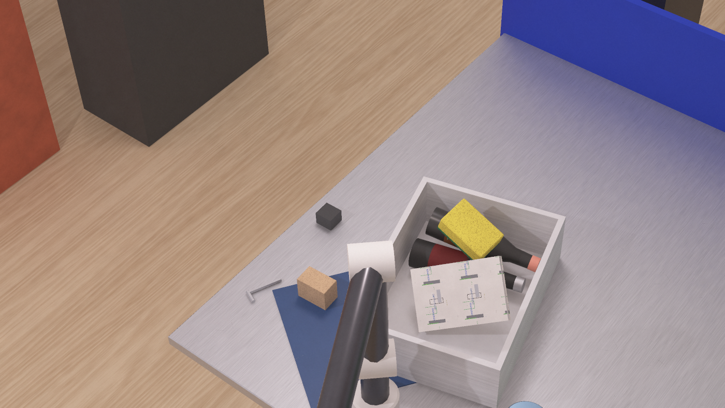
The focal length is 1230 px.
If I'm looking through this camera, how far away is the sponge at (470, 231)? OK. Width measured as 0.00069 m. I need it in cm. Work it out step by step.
0.00069 m can't be right, so I'll go by the picture.
Real span ≈ 11.0 cm
Edges: (449, 212), (491, 250)
Span in pixels = √((491 − 449)² + (250 − 212)²) = 57 px
Distance = focal length × real span / span in pixels = 1230 × 11.0 / 57 = 237.4 cm
